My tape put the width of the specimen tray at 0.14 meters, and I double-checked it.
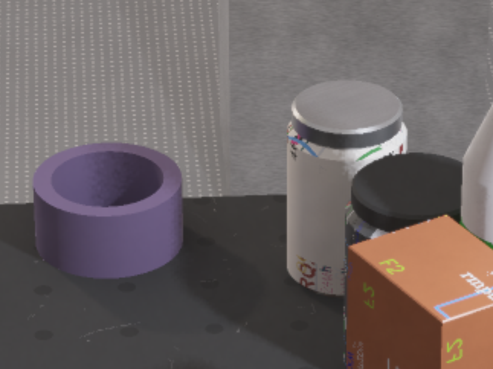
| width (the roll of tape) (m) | 0.1 |
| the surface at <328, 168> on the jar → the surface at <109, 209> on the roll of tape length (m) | 0.16 |
